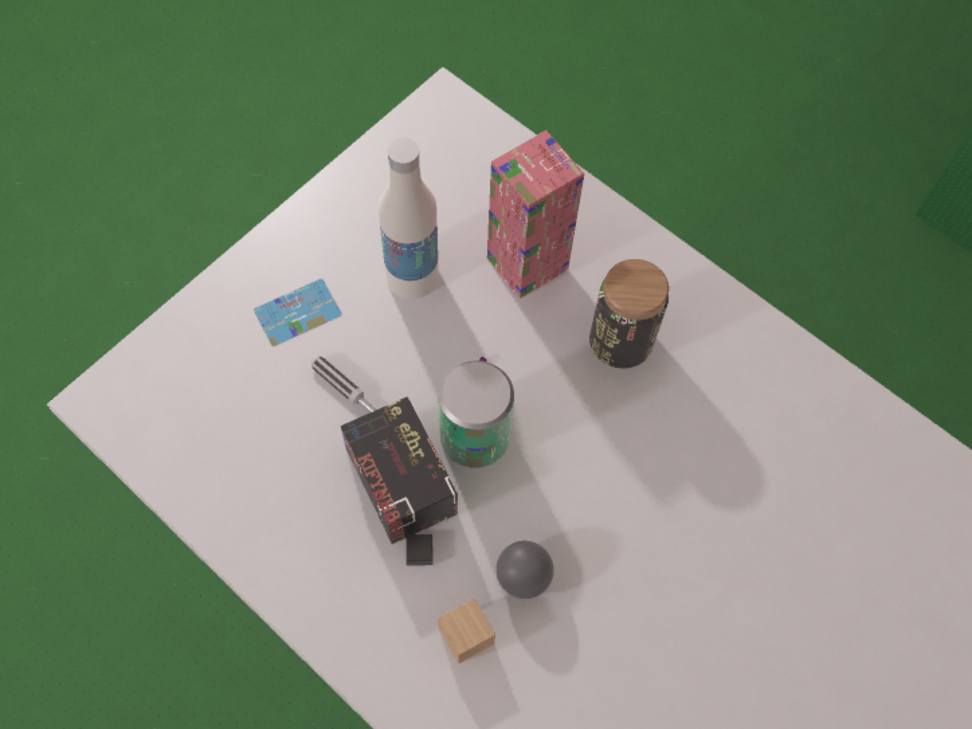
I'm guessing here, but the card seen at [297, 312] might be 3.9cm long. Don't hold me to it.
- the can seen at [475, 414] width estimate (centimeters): 7
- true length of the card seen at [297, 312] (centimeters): 8.2
